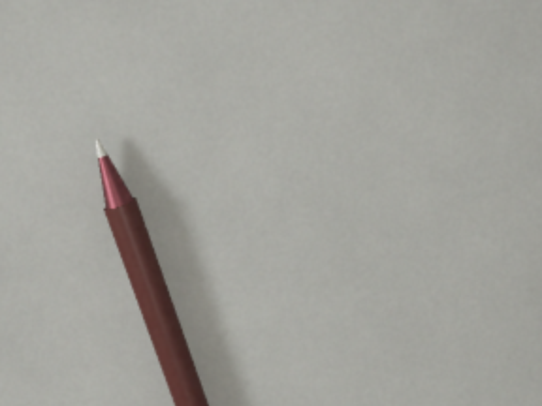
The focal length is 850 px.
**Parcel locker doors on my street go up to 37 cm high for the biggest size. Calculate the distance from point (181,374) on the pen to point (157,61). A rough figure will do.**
7 cm

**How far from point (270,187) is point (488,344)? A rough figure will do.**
7 cm

